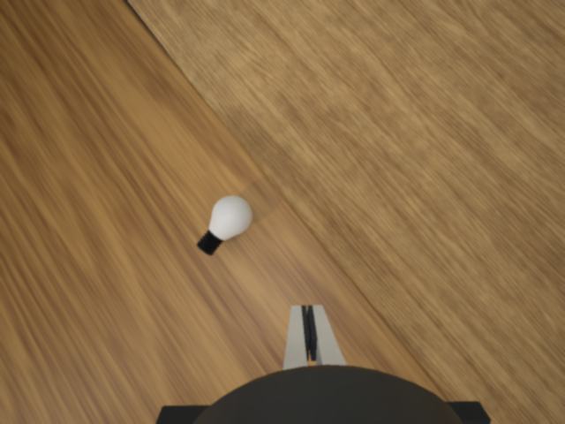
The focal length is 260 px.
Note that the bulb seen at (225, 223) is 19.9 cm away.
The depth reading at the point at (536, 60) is 95.9 cm.
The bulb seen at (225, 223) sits 19.9 cm from the camera.
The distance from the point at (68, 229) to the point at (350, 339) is 27.2 cm.
